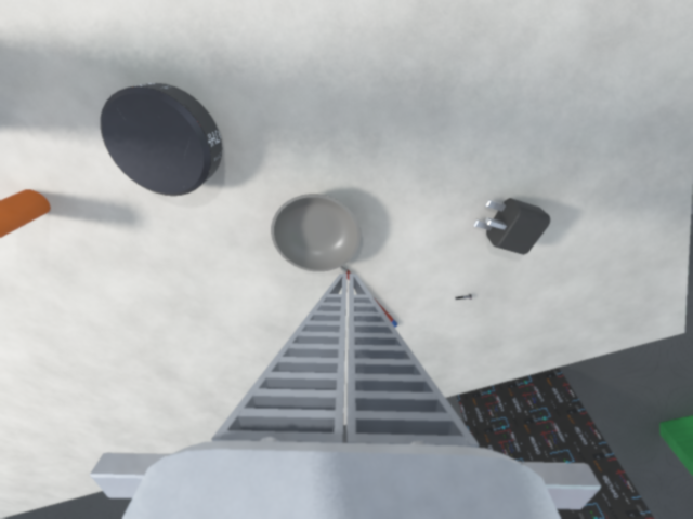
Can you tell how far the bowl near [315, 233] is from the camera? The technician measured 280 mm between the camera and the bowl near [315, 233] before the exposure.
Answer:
280 mm.
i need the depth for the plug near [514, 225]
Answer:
243 mm.
